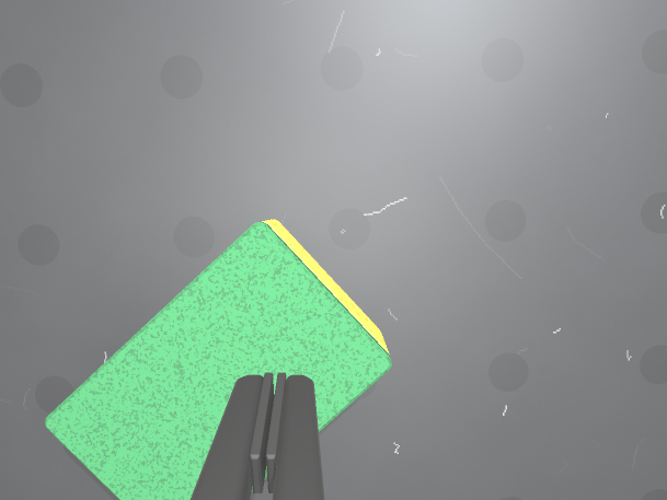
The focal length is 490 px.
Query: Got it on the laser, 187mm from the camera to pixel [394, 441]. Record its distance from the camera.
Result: 187mm from the camera.
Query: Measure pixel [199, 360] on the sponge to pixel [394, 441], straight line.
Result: Straight line: 85mm.
